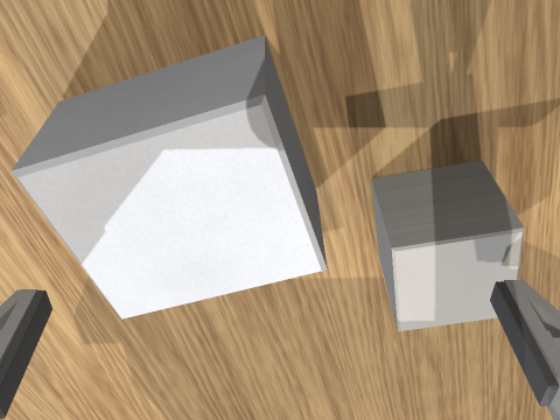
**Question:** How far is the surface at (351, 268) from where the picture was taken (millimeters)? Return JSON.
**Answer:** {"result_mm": 170}

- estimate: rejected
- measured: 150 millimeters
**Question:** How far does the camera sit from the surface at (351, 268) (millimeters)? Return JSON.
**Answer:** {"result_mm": 150}

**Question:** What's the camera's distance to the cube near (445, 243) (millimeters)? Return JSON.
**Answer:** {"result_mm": 109}

